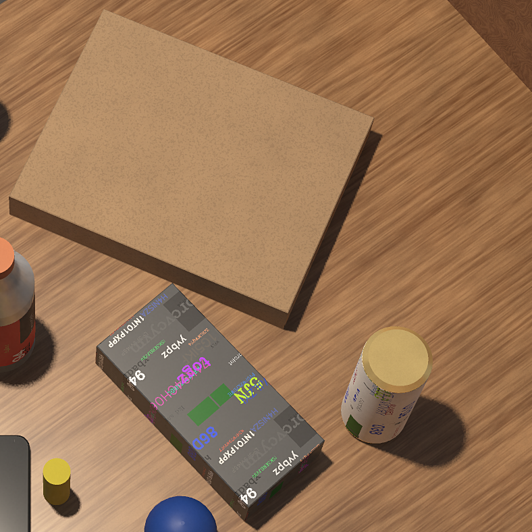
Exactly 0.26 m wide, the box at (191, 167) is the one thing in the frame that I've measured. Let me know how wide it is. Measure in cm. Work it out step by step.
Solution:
Physical span ≈ 26.0 cm (your figure)
So the width is 26.0 cm.
